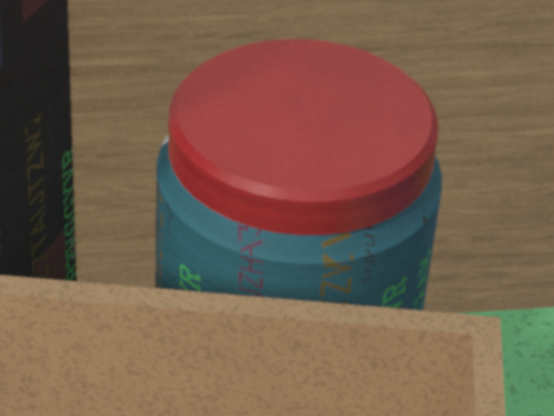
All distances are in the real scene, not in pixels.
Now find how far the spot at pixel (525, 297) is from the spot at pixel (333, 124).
Approximately 108.5cm.
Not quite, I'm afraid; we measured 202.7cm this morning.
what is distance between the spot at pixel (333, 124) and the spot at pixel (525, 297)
You said it's 202.7cm.
